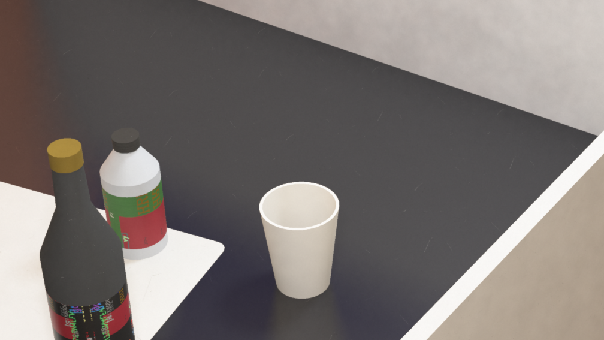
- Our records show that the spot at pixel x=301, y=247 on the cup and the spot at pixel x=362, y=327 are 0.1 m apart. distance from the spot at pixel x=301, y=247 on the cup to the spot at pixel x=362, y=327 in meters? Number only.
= 0.1
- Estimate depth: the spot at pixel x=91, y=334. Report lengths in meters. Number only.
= 1.3
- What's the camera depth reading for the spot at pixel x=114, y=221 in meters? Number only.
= 1.5
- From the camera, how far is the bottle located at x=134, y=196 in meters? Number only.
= 1.5
